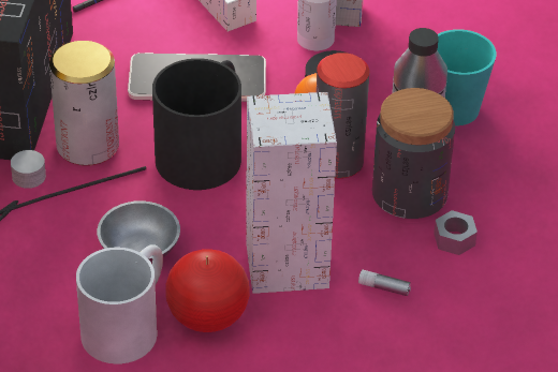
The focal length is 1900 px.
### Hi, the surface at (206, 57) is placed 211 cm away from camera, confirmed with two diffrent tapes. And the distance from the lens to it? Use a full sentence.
The camera is separated from the surface at (206, 57) by 211 cm.

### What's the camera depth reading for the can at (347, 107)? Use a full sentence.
The can at (347, 107) has a depth from the camera of 191 cm.

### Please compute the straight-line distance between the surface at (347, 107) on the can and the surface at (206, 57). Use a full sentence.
Taking depth into account, the surface at (347, 107) on the can and the surface at (206, 57) are 26 cm apart.

